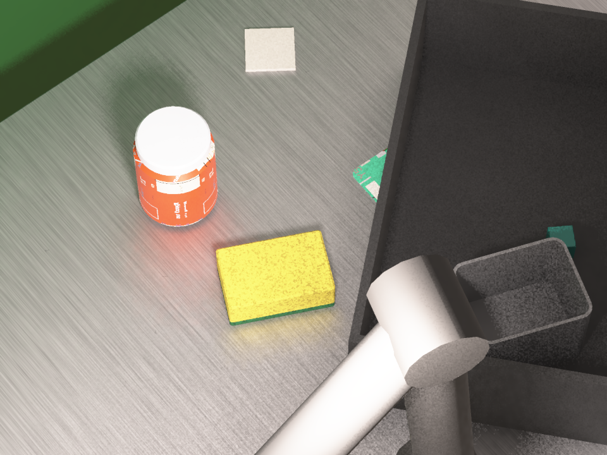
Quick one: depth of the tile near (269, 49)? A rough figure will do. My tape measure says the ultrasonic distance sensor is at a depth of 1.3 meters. 2.1 meters
